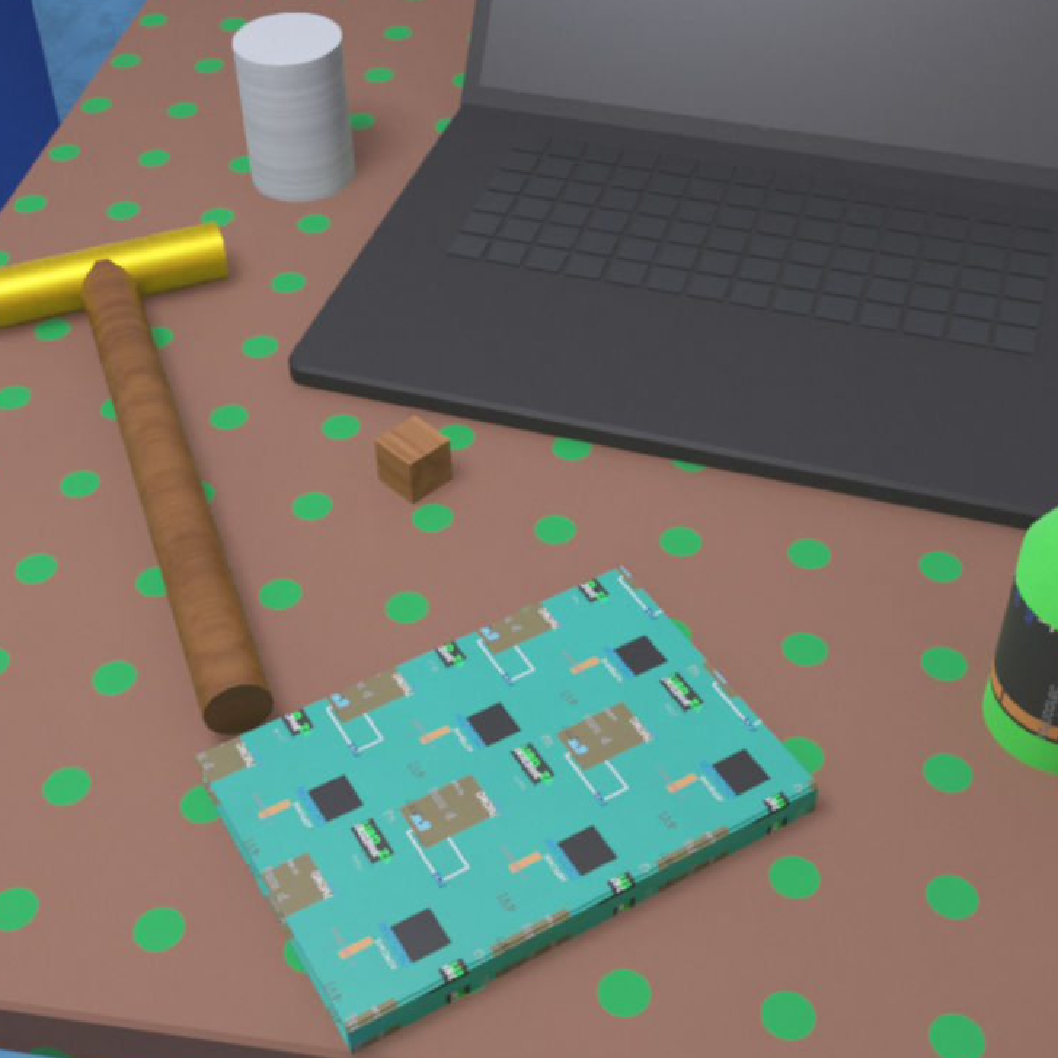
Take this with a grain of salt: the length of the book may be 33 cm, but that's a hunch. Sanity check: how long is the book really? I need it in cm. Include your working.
Depth ≈ 55.2 cm
Endpoints: (271, 906), (715, 671)
Apparent span = √((715 − 271)² + (906 − 671)²) = 502 px
Focal length ≈ 1680 px
Physical span = depth × apparent span / focal length = 55.2 × 502 / 1680 = 16.5 cm
